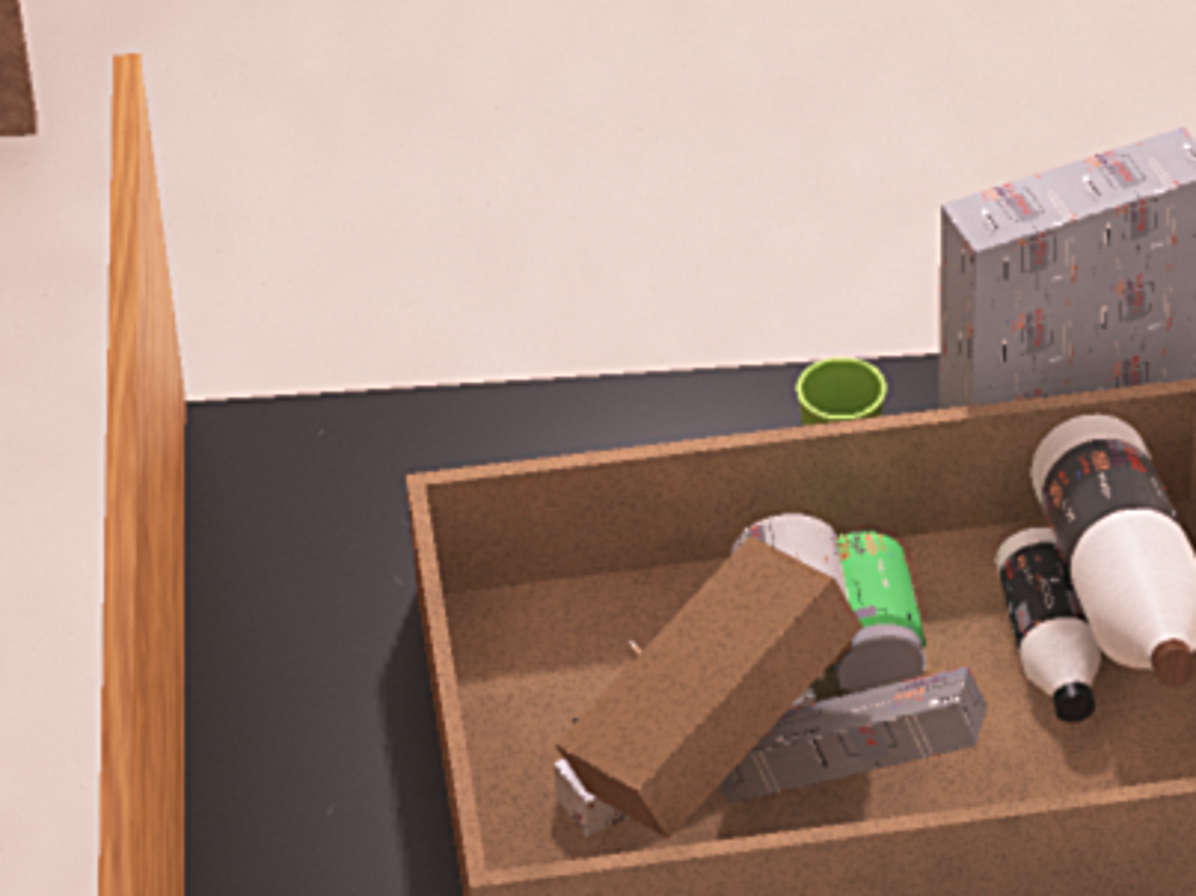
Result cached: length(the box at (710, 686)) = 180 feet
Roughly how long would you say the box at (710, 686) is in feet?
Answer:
That 180 feet doesn't fit this picture. I'd estimate 0.7 feet.
